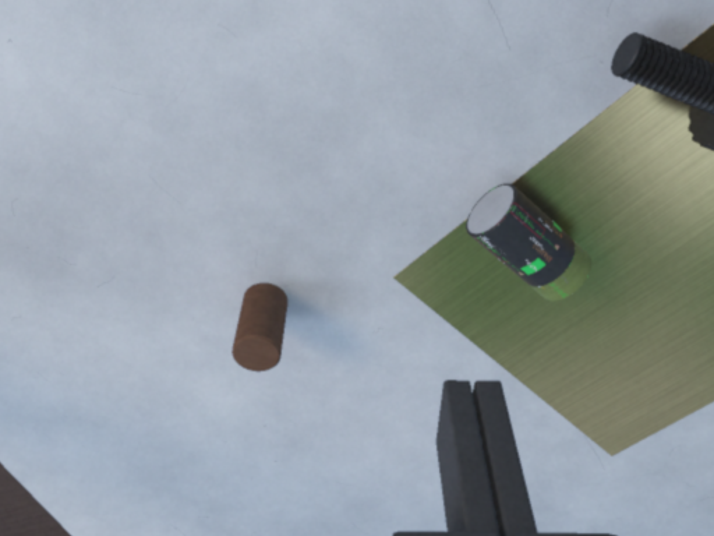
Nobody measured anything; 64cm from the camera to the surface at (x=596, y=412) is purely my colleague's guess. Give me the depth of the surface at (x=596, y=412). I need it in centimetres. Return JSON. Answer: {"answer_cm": 46.3}
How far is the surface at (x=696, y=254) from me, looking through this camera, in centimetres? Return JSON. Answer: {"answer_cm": 38.9}
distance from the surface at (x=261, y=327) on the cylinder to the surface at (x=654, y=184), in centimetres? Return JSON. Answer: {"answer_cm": 21.8}
